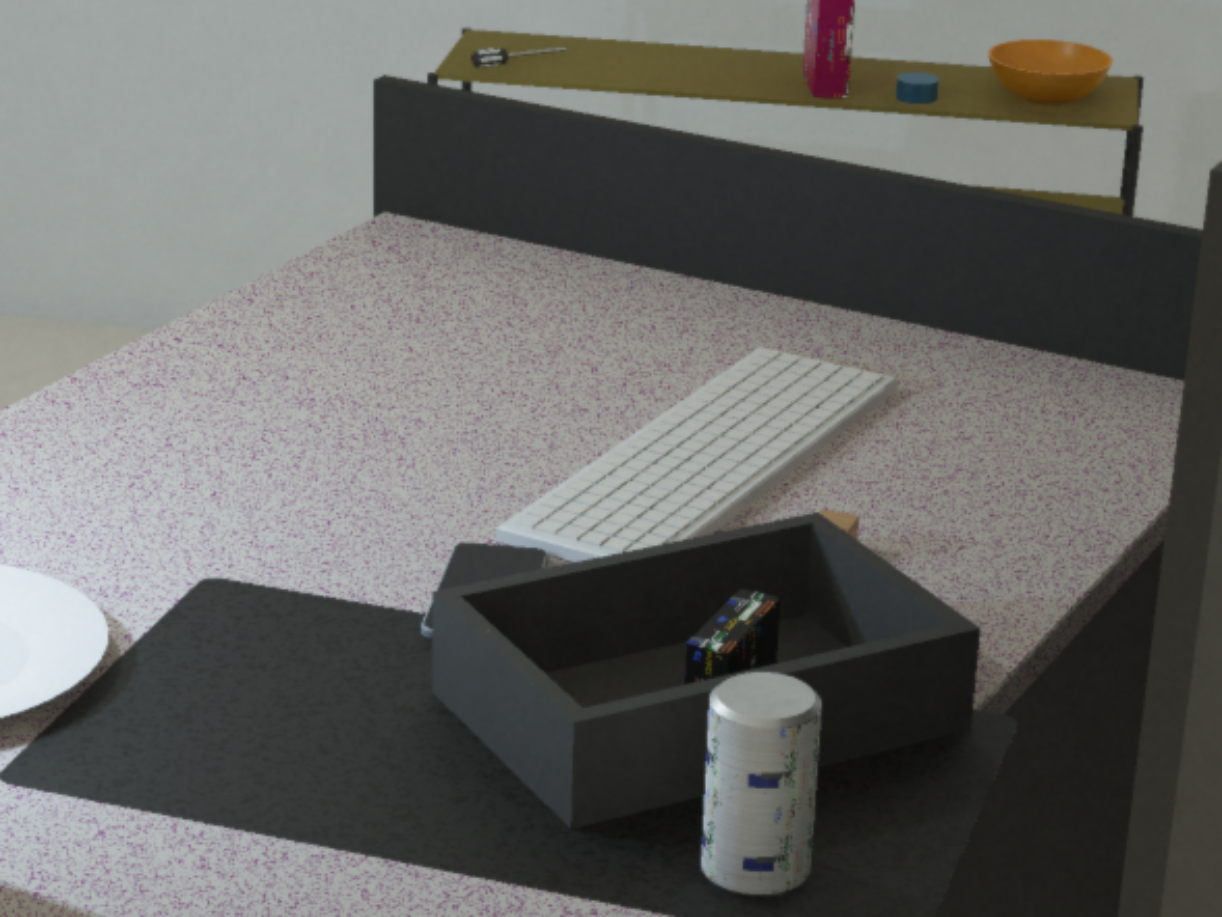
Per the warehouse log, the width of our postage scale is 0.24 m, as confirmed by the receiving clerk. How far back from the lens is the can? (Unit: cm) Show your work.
True size ≈ 6.3 cm
Endpoints: (706, 781), (814, 788)
Size in the image = √((814 − 706)² + (788 − 781)²) = 108 px
Focal length ≈ 3020 px
Depth = focal length × true size ÷ size in the image = 3020 × 6.3 ÷ 108 = 176.2 cm
